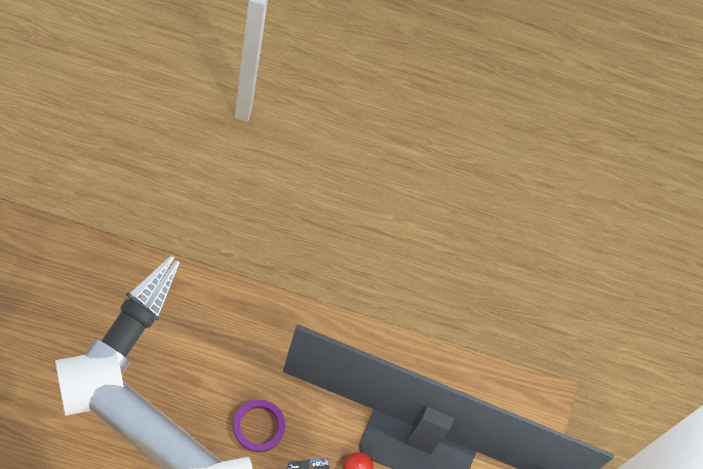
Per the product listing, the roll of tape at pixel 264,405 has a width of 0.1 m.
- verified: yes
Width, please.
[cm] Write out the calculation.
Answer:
Actual size ~ 10.0 cm (given)
No estimate is needed, so the answer is 10.0 cm.
